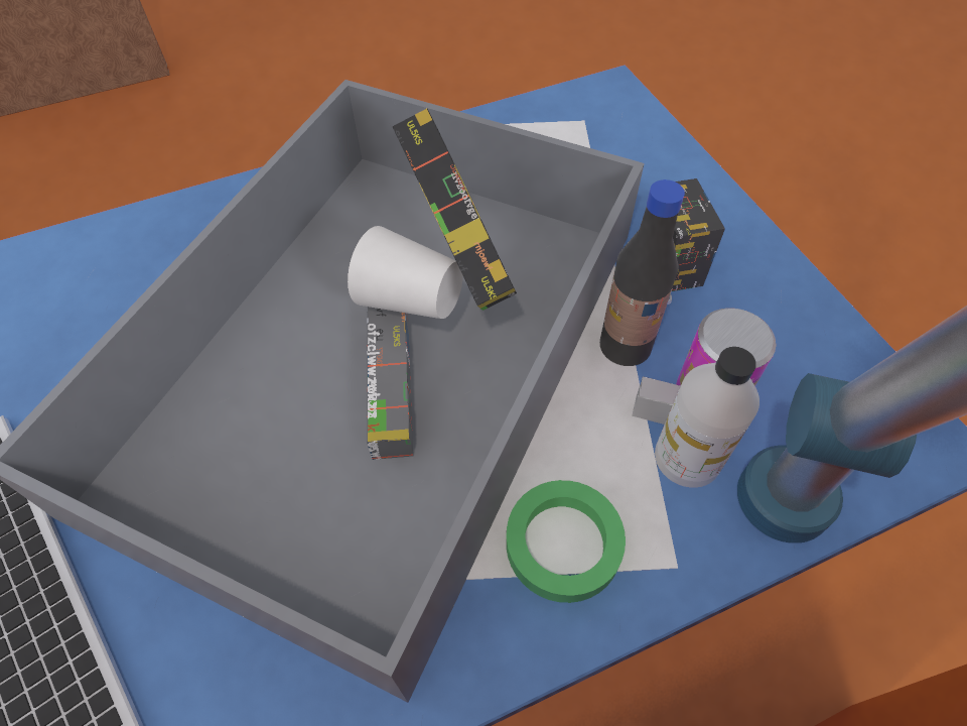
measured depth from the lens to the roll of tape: 67 cm.
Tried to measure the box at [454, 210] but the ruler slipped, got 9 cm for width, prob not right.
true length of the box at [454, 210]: 21 cm.
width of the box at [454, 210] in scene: 4 cm.
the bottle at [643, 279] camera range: 67 cm.
